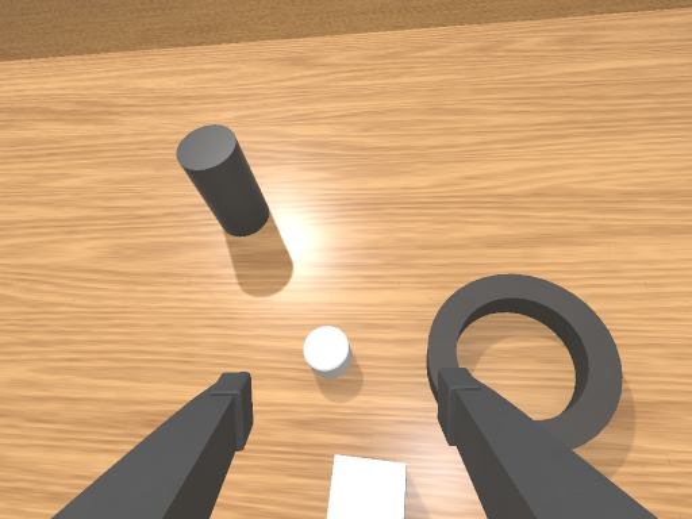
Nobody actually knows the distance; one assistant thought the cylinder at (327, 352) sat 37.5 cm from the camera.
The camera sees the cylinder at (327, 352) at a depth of 27.9 cm.
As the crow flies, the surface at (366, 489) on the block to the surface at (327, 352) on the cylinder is 8.5 cm.
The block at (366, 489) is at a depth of 22.2 cm.
